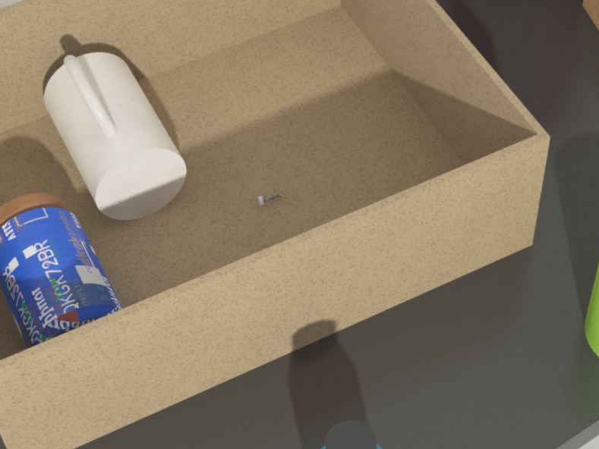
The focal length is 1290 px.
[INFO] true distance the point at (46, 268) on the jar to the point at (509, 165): 0.32 m
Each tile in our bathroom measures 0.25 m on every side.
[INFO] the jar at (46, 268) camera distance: 0.87 m
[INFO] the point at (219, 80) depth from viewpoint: 1.07 m
